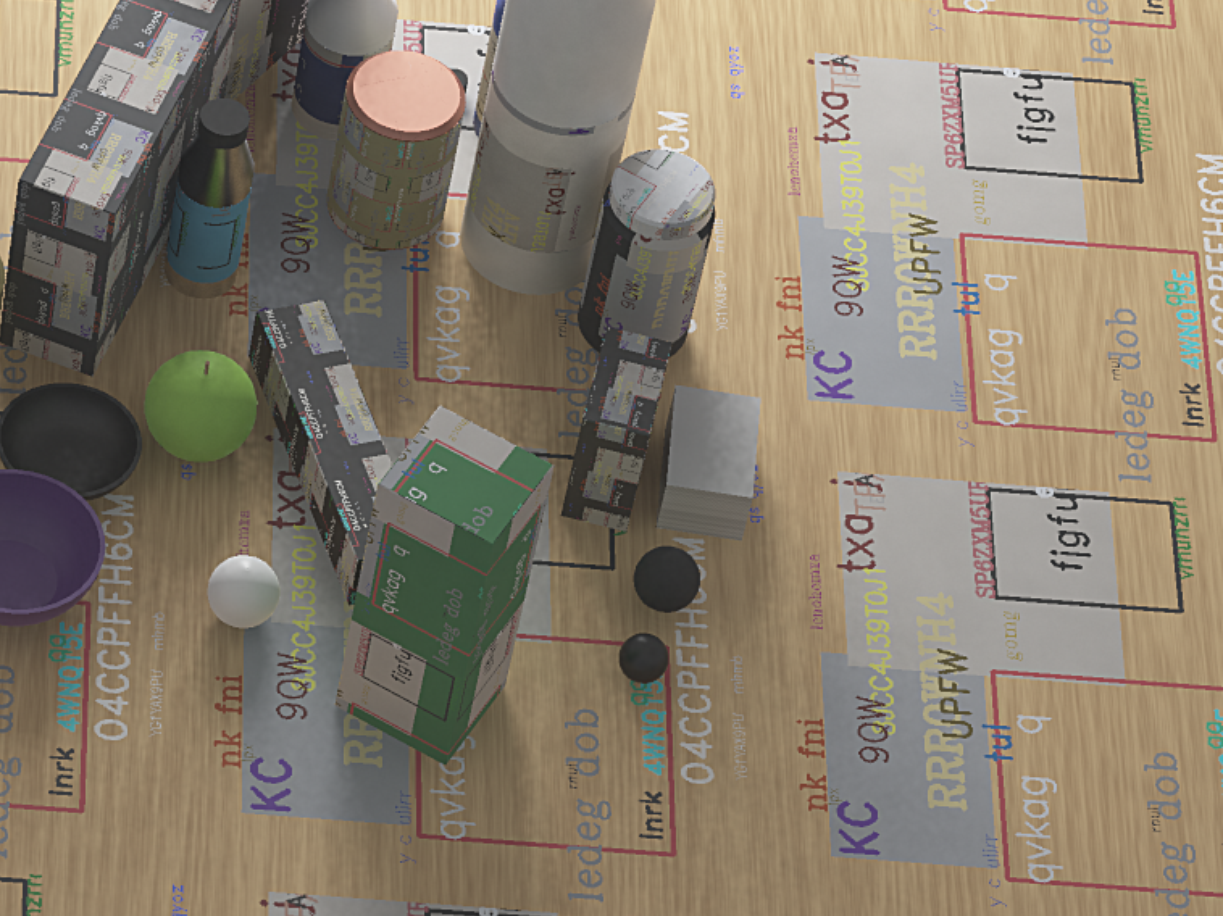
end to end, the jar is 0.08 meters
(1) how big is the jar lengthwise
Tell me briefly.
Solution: I'll go with the given 0.08 meters.
